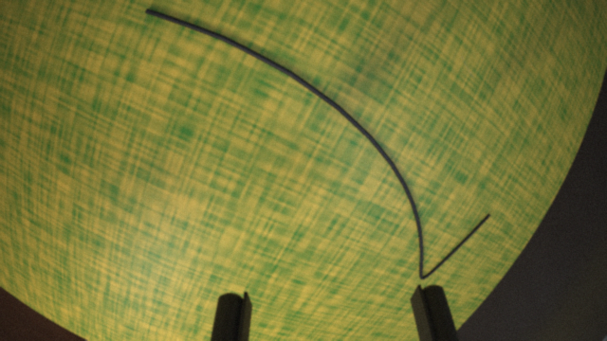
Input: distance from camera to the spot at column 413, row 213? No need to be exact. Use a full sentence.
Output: The scene depth at the spot at column 413, row 213 is 0.2 m.
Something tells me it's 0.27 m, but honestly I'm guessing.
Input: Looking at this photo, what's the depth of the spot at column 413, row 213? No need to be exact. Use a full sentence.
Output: The spot at column 413, row 213 has a depth from the camera of 0.2 m.
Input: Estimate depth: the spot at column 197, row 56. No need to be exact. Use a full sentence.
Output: The scene depth at the spot at column 197, row 56 is 0.14 m.
